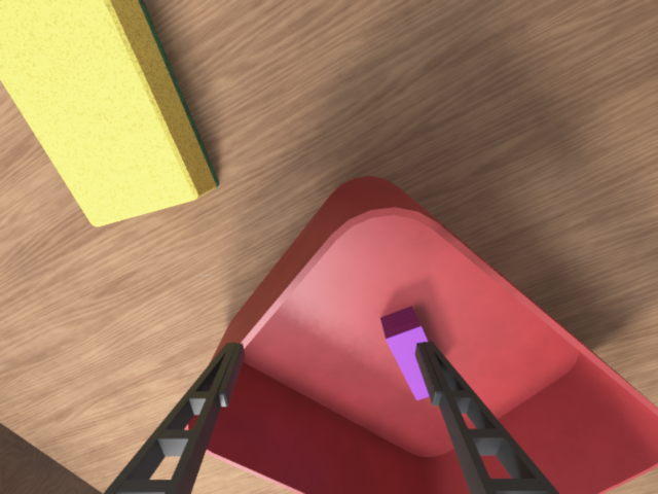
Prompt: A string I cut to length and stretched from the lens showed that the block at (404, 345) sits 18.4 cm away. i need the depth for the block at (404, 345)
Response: 18.4 cm

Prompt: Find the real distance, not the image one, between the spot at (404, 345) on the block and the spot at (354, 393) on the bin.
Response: 8 cm

